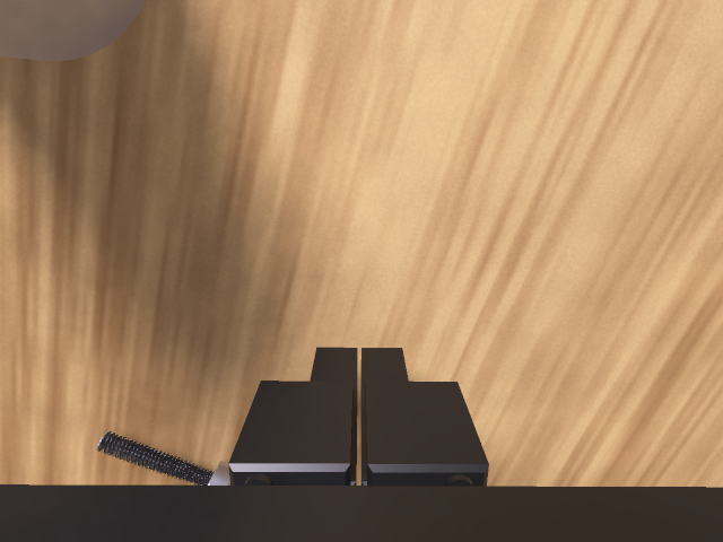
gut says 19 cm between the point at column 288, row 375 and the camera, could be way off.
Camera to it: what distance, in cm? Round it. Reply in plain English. The distance from the camera to the point at column 288, row 375 is 16 cm.
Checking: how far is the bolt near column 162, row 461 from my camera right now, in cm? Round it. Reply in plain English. The range from the camera to the bolt near column 162, row 461 is 17 cm.
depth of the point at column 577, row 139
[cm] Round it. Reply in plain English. The distance from the camera to the point at column 577, row 139 is 13 cm.
